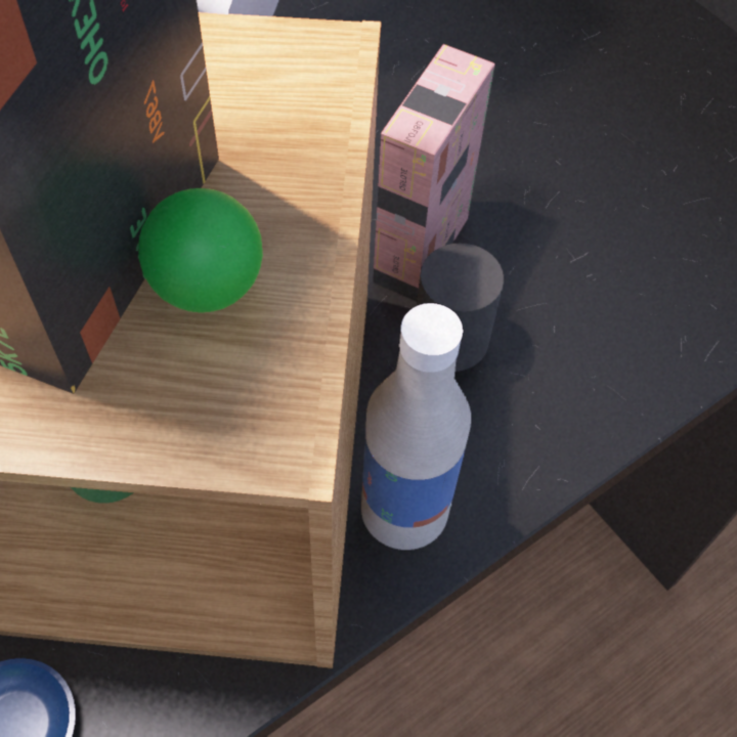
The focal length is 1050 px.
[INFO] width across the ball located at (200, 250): 5.3 cm
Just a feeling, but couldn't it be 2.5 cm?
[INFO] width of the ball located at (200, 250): 5.3 cm
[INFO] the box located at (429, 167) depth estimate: 67.4 cm
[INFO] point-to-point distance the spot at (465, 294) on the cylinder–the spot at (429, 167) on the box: 9.2 cm
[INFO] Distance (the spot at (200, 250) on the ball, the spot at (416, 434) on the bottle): 19 cm
